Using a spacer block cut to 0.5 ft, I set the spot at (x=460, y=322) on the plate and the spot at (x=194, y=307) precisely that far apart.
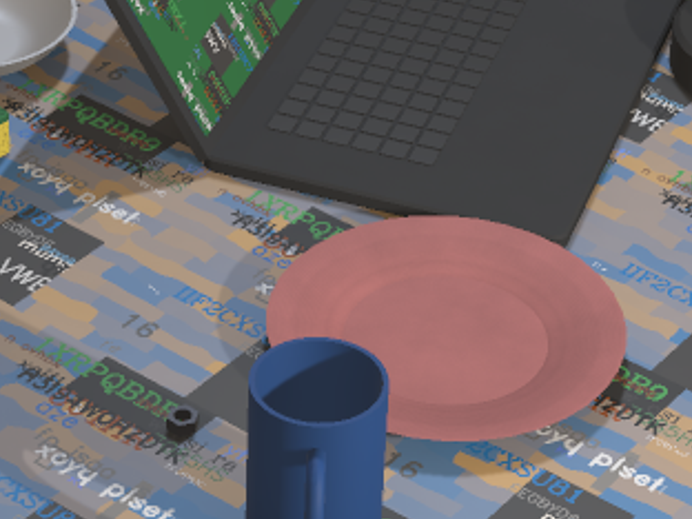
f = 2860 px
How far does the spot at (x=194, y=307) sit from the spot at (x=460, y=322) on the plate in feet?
0.5 ft.
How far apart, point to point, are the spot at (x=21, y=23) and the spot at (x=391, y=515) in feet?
About 1.7 ft.
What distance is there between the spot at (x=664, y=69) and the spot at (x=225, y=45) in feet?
About 1 ft.
